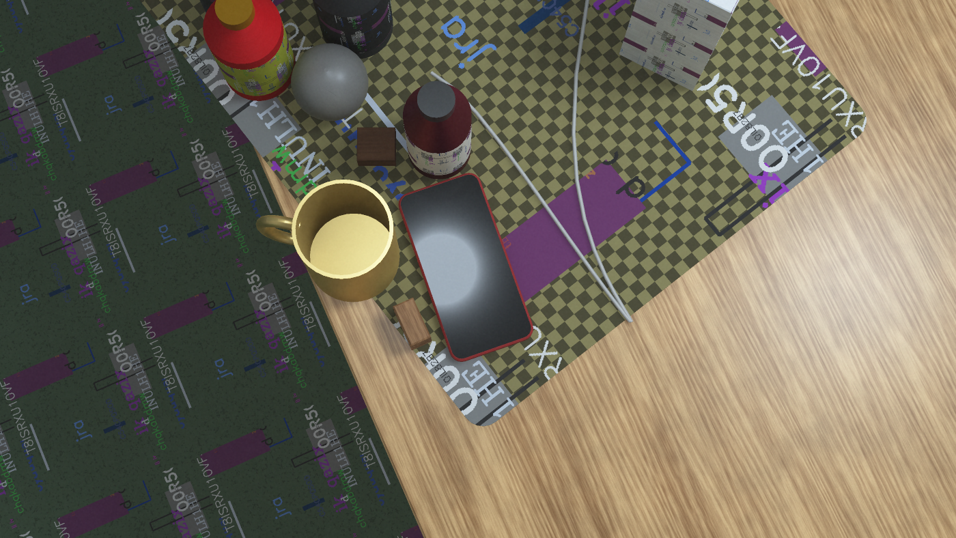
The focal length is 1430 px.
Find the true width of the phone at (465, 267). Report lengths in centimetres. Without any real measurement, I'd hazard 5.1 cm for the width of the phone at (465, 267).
7.4 cm.
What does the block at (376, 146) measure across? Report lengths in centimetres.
3.3 cm.
